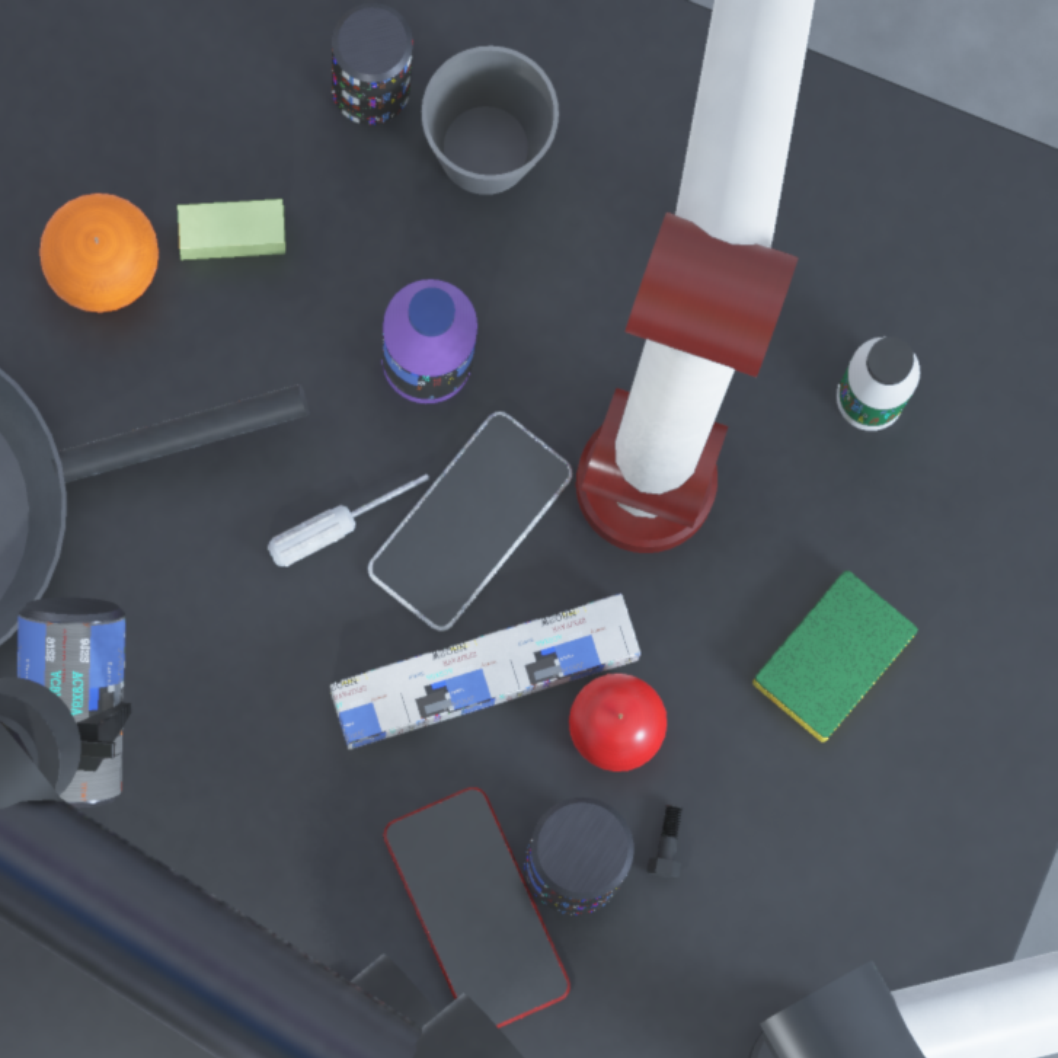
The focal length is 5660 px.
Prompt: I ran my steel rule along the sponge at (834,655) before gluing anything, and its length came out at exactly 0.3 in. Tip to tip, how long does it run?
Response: Roughly 0.3 ft. The 0.3 in figure must have the wrong number or unit.

